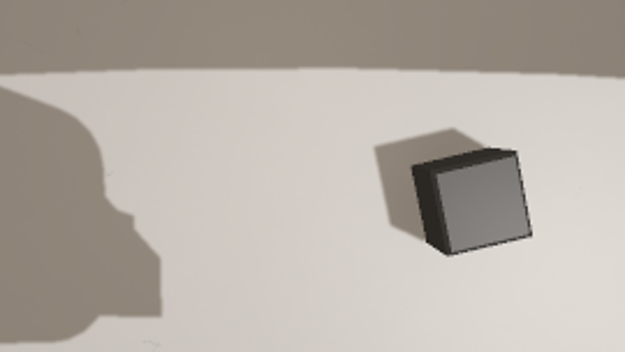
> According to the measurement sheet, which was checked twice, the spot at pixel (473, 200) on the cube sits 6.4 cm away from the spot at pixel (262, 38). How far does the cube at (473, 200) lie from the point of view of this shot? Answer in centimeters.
The distance from the camera to the cube at (473, 200) is 16 cm.
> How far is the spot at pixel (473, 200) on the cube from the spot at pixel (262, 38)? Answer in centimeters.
Taking depth into account, the spot at pixel (473, 200) on the cube and the spot at pixel (262, 38) are 6.4 cm apart.
